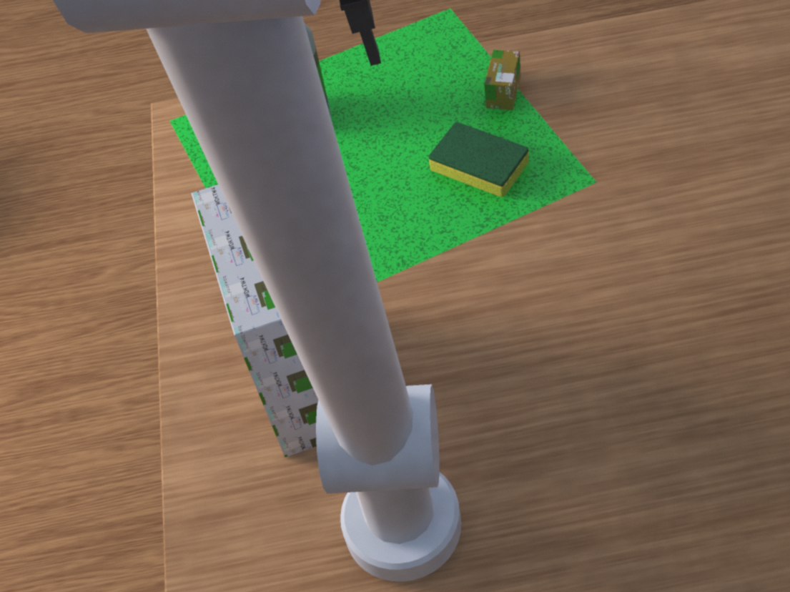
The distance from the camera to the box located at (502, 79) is 1.34 metres.
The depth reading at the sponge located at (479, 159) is 1.28 metres.
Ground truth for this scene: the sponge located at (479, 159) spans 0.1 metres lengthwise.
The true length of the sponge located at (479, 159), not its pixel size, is 0.1 metres.
